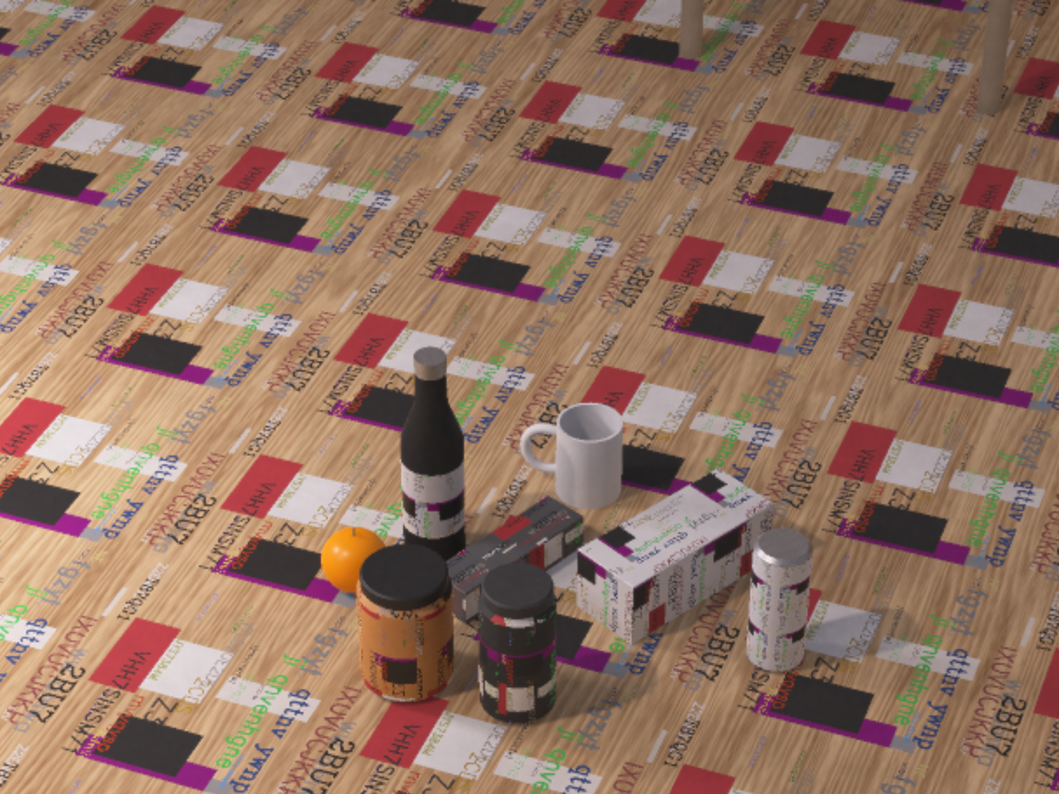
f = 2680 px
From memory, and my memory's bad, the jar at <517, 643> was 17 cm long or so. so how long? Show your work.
Depth ≈ 237.4 cm
Endpoints: (517, 562), (517, 723)
Apparent size = 723 - 562 = 161 px
Actual size = depth * apparent size / focal length = 237.4 * 161 / 2680 = 14.3 cm
